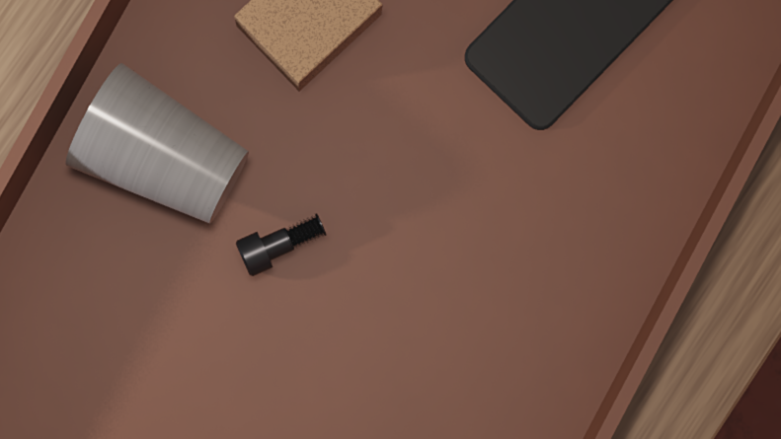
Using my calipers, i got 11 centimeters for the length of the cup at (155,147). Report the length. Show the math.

True size = 11.0 cm (given)
So the length is 11.0 cm.
